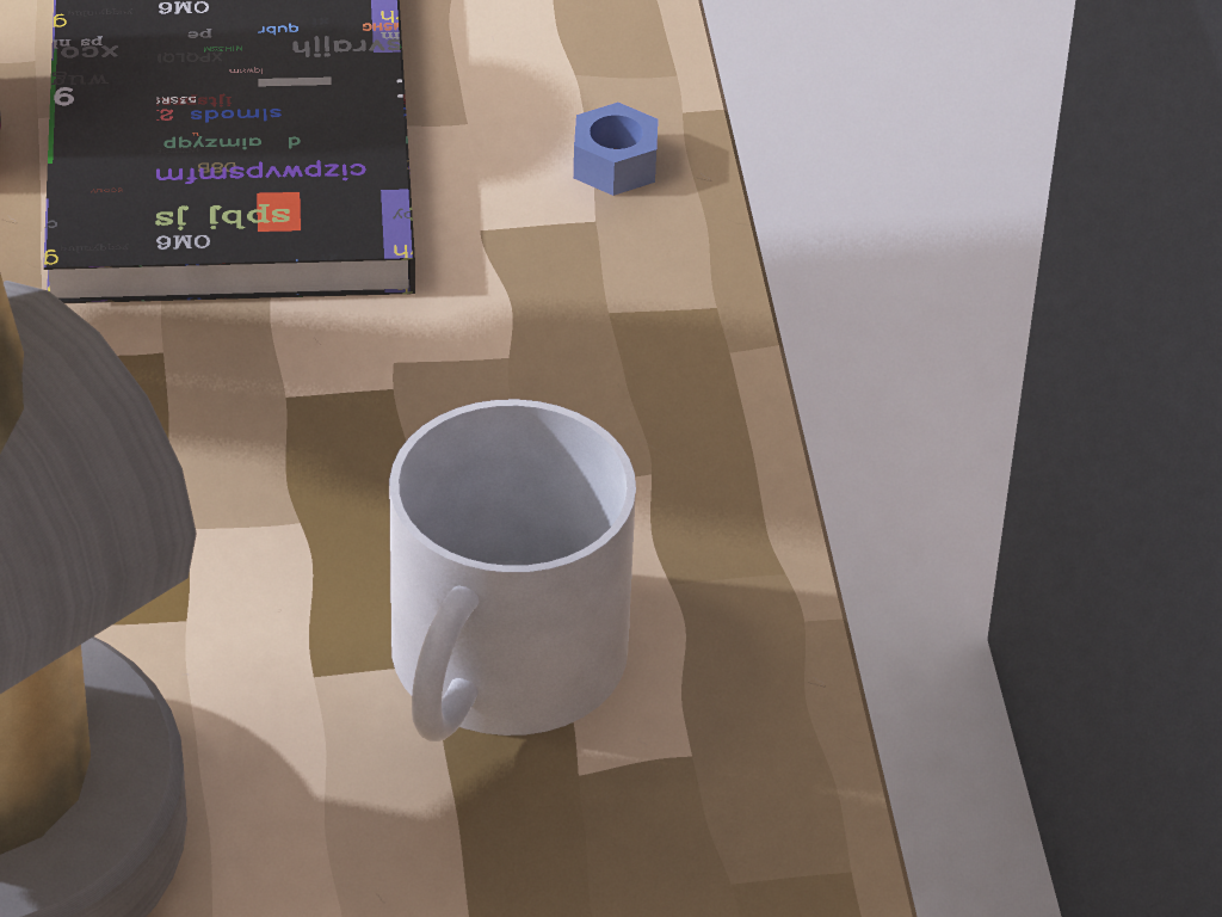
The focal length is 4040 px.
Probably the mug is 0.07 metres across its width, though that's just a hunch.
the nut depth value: 1.59 metres
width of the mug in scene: 0.08 metres
